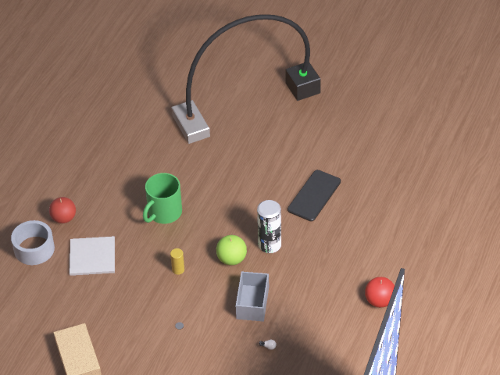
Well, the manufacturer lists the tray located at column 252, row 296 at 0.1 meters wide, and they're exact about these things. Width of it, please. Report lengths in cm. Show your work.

True size = 10.0 cm (as stated)
Answer: 10.0 cm
